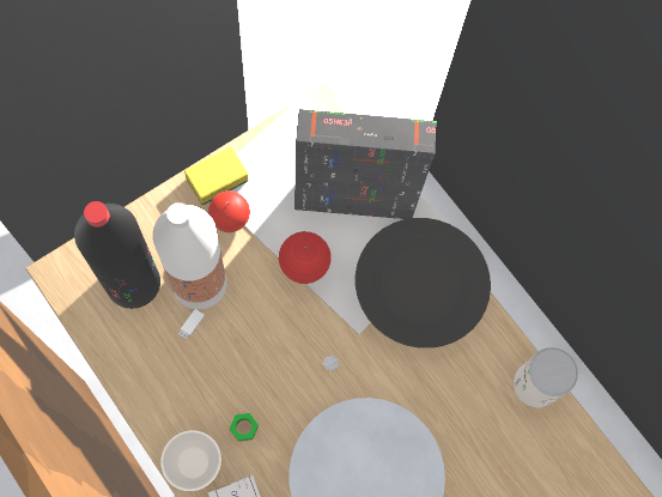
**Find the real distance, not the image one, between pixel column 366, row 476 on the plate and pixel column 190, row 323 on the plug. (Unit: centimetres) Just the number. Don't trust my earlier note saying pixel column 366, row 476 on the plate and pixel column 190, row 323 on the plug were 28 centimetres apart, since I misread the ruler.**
37

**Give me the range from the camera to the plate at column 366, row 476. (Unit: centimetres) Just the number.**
142

